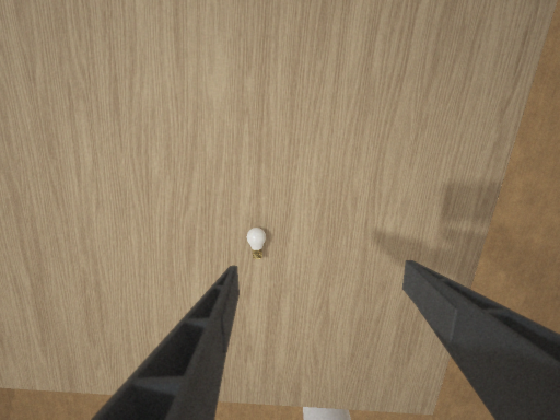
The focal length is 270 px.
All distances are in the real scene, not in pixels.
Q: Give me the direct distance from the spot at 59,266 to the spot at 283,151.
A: 36.1 centimetres
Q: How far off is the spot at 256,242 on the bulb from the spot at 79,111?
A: It comes to 27.2 centimetres.
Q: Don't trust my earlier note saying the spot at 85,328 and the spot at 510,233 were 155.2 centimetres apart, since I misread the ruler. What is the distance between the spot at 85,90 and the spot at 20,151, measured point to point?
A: About 12.2 centimetres apart.
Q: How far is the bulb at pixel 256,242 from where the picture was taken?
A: I'd say 34.6 centimetres.
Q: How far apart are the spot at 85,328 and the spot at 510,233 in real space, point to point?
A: ~150 centimetres
